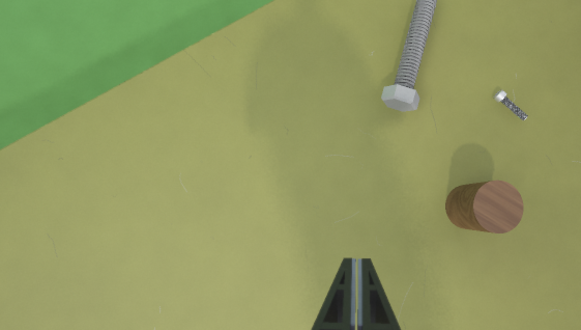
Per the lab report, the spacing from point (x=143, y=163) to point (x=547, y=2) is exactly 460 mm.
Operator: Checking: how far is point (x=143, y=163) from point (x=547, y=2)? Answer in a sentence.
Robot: Measured point to point, point (x=143, y=163) and point (x=547, y=2) are 460 mm apart.
